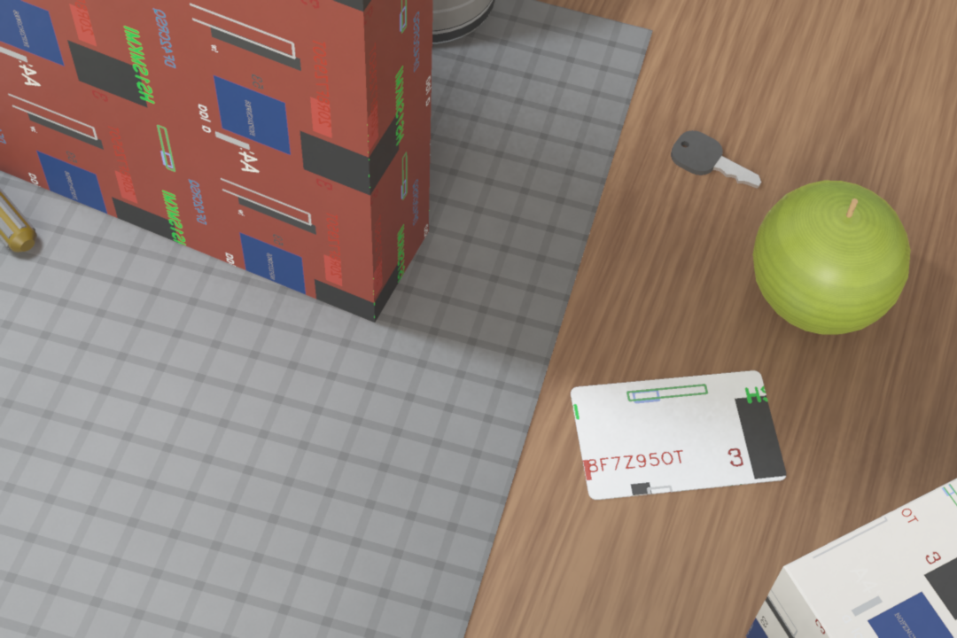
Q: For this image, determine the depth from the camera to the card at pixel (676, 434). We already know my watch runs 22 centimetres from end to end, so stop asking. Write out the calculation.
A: Actual span ≈ 8.5 cm
Edge pixels: (579, 444), (772, 424)
Span in the image = √((772 − 579)² + (444 − 424)²) = 194 px
Focal length ≈ 1470 px
Depth = focal length × actual span / span in the image = 1470 × 8.5 / 194 = 64.4 cm
